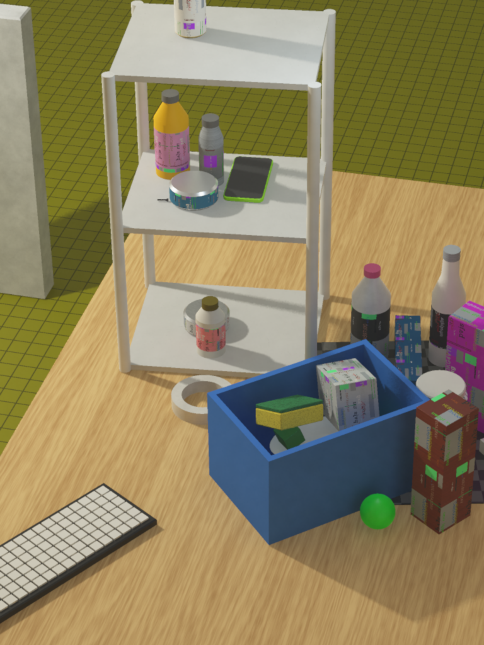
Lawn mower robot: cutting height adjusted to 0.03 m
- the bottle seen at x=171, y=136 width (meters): 0.06
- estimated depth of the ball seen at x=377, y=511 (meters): 2.87
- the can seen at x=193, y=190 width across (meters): 0.08
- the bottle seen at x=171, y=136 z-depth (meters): 3.17
